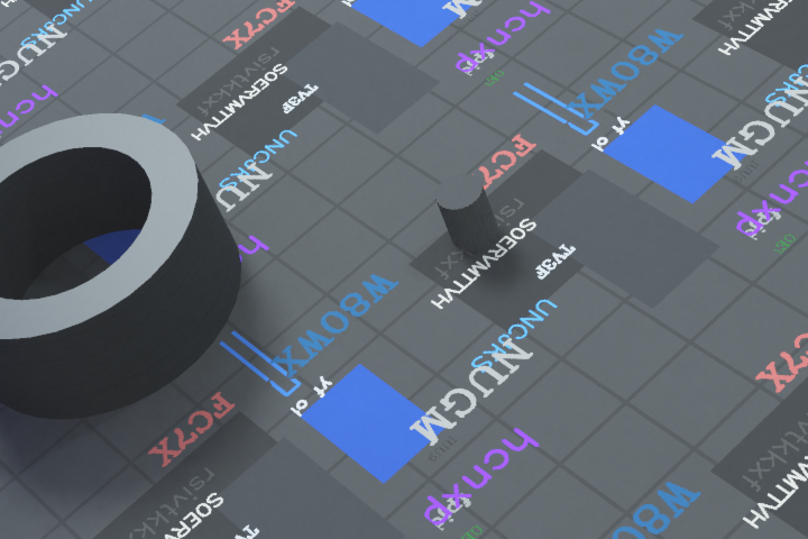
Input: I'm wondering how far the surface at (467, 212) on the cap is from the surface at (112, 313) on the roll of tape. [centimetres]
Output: approximately 13.3 cm
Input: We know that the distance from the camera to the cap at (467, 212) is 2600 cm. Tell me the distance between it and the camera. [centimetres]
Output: About 74.6 cm, going by the photo. Is 2600 cm a typo?
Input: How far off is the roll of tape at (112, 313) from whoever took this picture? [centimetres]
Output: approximately 72.6 cm
